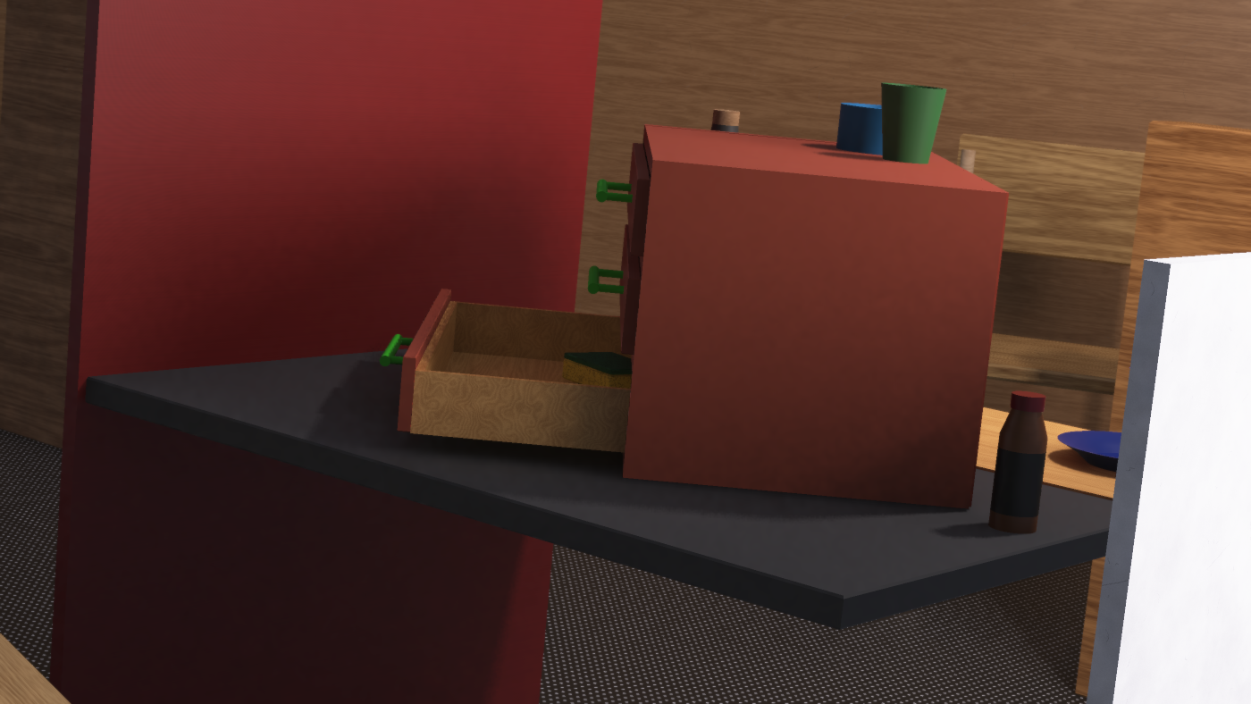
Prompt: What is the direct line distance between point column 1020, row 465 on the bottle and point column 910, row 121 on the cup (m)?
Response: 0.45 metres

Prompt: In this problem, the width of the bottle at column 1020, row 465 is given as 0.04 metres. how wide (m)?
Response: 0.04 metres

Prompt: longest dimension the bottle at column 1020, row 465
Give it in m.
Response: 0.12 metres

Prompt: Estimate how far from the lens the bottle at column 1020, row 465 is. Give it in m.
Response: 1.95 metres

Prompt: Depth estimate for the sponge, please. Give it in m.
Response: 2.32 metres

